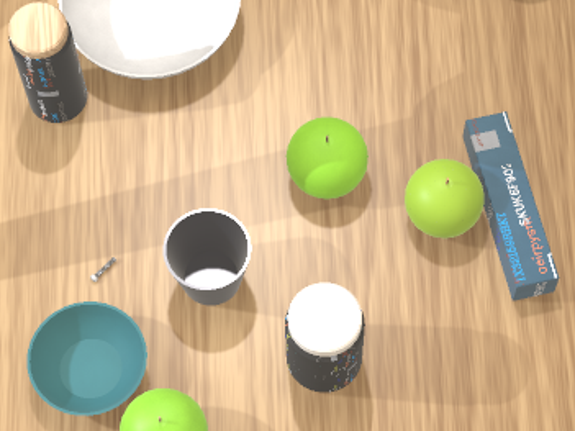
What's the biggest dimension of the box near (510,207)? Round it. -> Approx. 0.2 meters.
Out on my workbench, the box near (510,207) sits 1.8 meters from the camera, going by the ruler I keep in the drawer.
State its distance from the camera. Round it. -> 1.8 meters.
